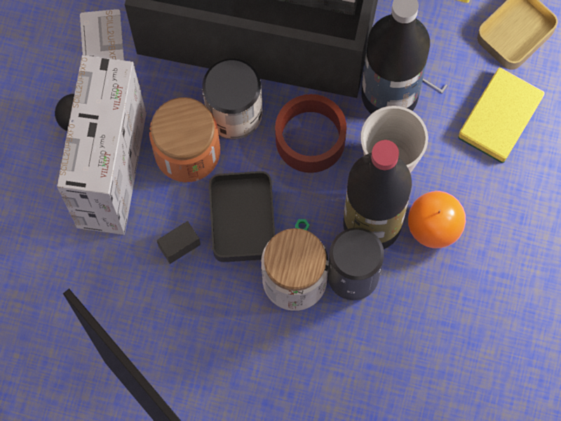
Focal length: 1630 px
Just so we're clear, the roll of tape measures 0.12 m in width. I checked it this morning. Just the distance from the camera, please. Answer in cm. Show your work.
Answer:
Actual size = 12.0 cm (given)
Edge pixels: (275, 129), (345, 137)
Size in pixels = √((345 − 275)² + (137 − 129)²) = 70 px
Depth = focal length × actual size ÷ size in pixels = 1630 × 12.0 ÷ 70 = 279.4 cm
